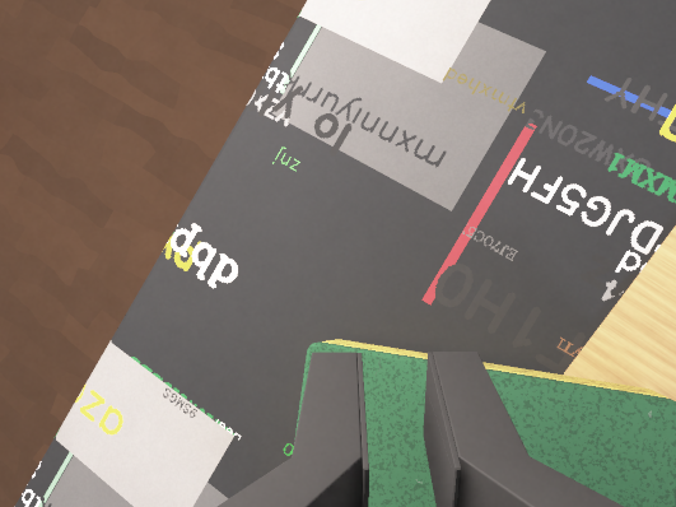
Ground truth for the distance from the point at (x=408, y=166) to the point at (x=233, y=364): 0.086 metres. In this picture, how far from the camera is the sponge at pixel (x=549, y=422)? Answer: In camera coordinates, the sponge at pixel (x=549, y=422) has a depth of 0.147 metres.
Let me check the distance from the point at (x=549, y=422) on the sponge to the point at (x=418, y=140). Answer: In the real scene, the point at (x=549, y=422) on the sponge and the point at (x=418, y=140) are separated by 0.091 metres, point to point.
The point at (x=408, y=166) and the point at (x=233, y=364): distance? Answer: The point at (x=408, y=166) and the point at (x=233, y=364) are 0.086 metres apart.
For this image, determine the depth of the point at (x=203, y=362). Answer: The point at (x=203, y=362) sits 0.201 metres from the camera.
